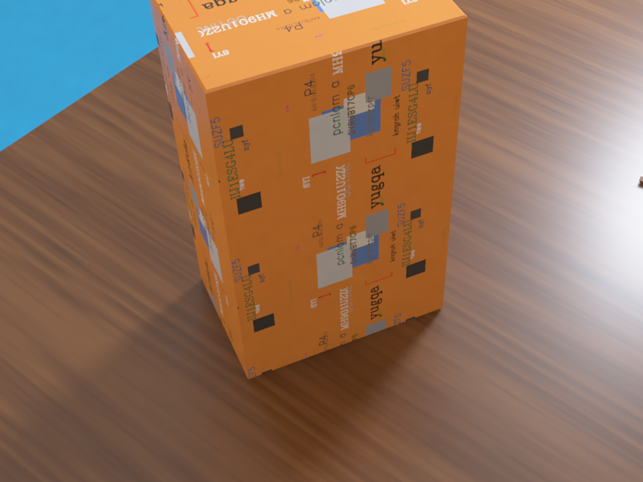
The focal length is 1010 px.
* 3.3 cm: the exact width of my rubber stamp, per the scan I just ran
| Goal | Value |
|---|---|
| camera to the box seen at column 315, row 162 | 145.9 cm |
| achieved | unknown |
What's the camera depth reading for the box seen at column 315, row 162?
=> about 36 cm
